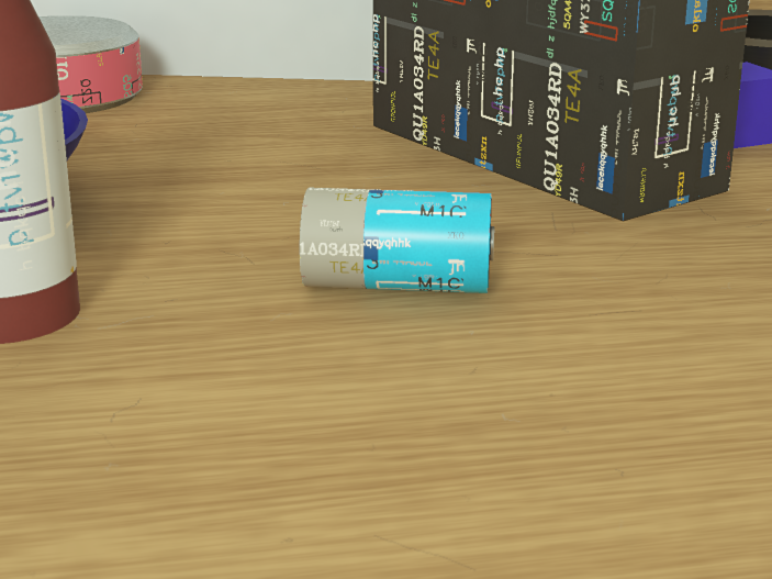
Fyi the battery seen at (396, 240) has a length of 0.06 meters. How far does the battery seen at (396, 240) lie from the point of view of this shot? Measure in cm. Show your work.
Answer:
True span ≈ 6.0 cm (as stated)
Edge pixels: (299, 237), (493, 243)
Span in the image = √((493 − 299)² + (243 − 237)²) = 194 px
Focal length ≈ 1240 px
Distance from the camera = focal length × true span / span in the image = 1240 × 6.0 / 194 = 38.4 cm
